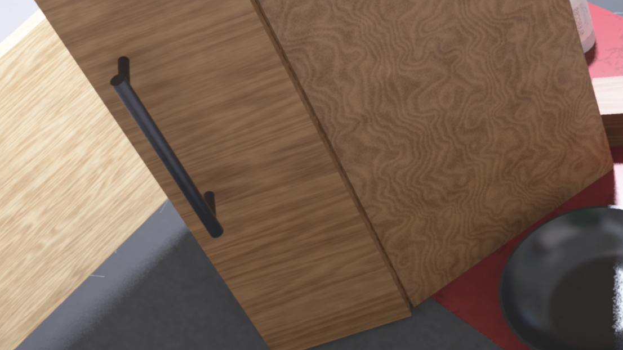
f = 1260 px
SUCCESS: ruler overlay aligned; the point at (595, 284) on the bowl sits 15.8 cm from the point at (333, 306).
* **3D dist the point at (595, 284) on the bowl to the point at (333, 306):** 15.8 cm
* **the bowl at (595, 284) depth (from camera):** 75.8 cm
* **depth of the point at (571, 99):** 75.7 cm
